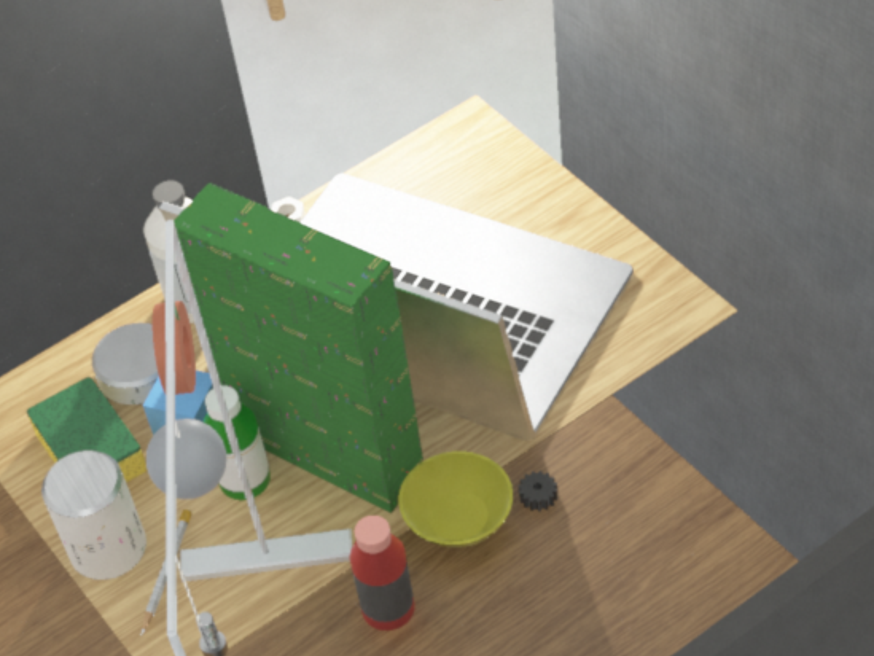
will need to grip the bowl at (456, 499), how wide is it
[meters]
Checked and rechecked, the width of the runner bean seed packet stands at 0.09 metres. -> It measures about 0.1 metres.
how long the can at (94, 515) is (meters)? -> Probably 0.12 metres.
